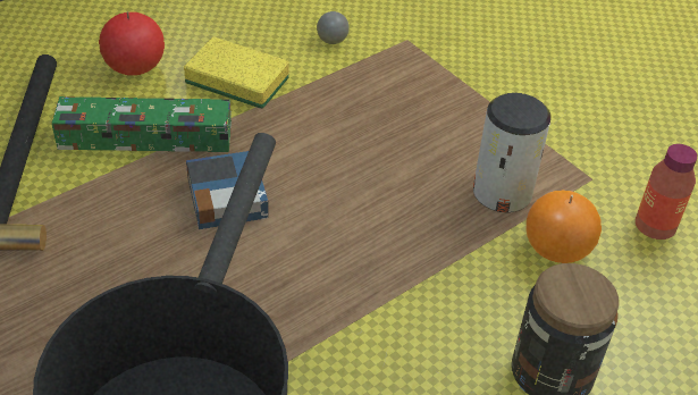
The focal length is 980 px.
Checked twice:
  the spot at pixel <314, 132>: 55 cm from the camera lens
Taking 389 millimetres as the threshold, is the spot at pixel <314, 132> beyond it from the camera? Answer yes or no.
yes

